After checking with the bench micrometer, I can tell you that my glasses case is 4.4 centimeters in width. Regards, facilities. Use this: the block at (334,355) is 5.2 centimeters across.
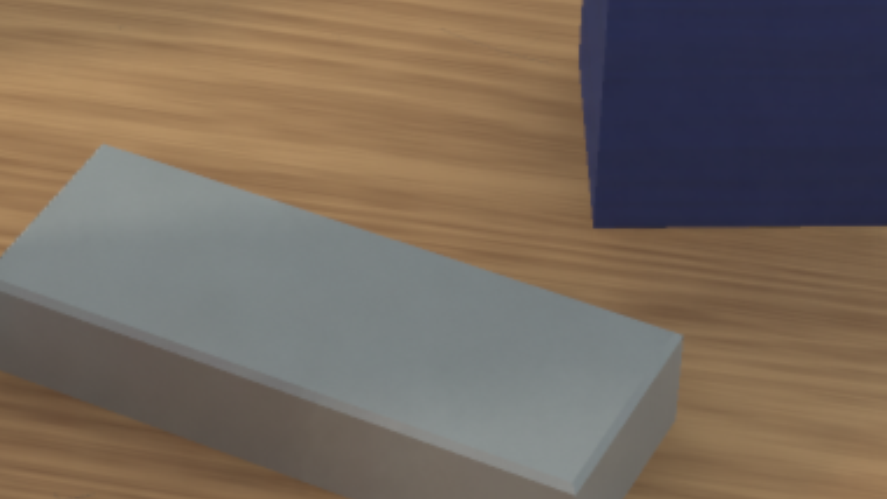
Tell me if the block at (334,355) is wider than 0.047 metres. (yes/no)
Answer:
yes
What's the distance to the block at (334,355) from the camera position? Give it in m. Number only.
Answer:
0.607
